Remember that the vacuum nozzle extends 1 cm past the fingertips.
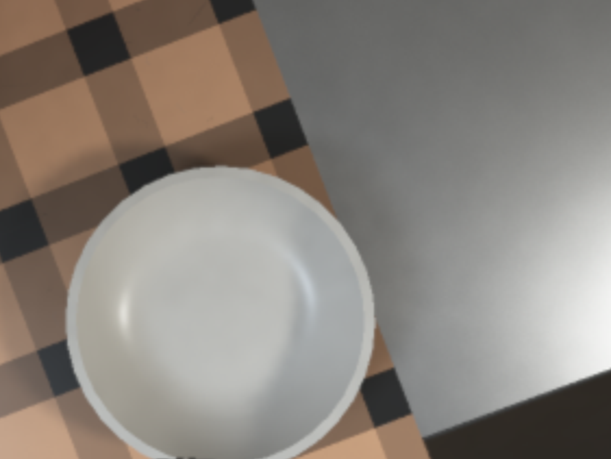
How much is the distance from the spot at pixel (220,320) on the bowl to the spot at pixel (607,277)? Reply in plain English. Straight-line distance, the spot at pixel (220,320) on the bowl to the spot at pixel (607,277): 12.3 cm.
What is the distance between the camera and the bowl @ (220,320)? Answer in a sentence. In camera coordinates, the bowl @ (220,320) has a depth of 22.9 cm.
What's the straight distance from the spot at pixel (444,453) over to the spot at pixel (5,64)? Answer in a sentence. The distance from the spot at pixel (444,453) to the spot at pixel (5,64) is 74.7 cm.
